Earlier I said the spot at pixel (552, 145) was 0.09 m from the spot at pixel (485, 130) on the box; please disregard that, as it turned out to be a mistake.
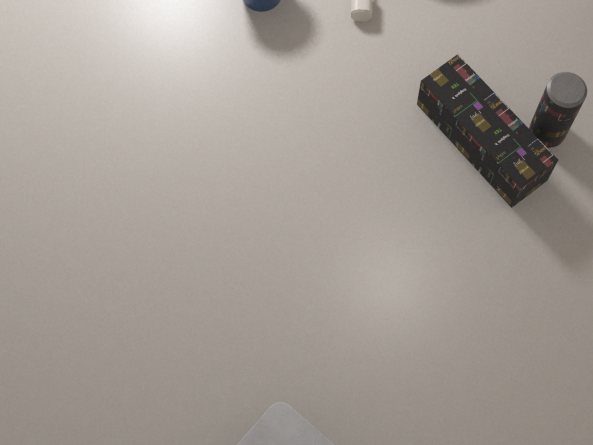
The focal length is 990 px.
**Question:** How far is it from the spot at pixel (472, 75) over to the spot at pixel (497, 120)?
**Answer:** Somewhere around 0.08 m.

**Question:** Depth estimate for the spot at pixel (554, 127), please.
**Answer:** Maybe 1.35 m.

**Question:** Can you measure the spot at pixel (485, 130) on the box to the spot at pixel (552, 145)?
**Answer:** It's about 0.12 m.

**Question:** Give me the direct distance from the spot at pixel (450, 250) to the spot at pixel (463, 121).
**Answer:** I get 0.18 m.

